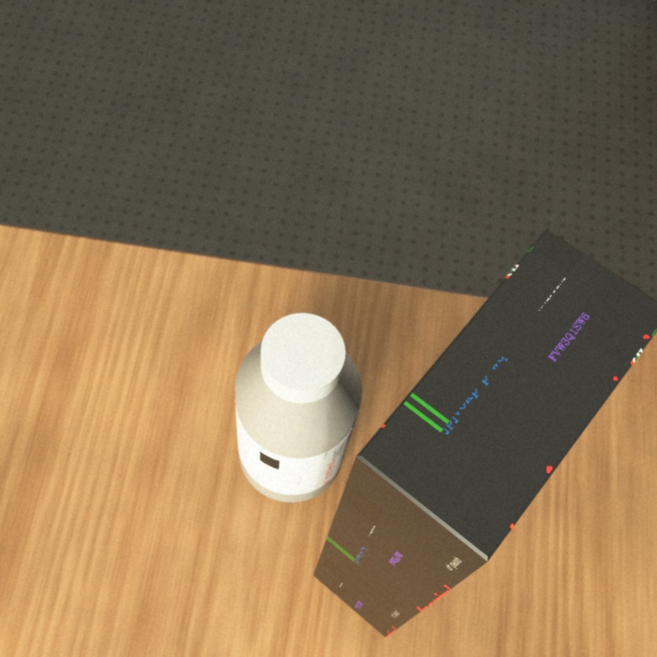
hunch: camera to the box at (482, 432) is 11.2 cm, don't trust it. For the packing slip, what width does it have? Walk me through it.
Distance from the camera ≈ 23.2 cm
Opposite edges: (412, 389), (543, 485)
Size in the image = √((543 - 412)² + (485 - 389)²) = 162 px
Focal length ≈ 890 px
Actual size = distance from the camera · size in the image / focal length = 23.2 · 162 / 890 = 4.2 cm
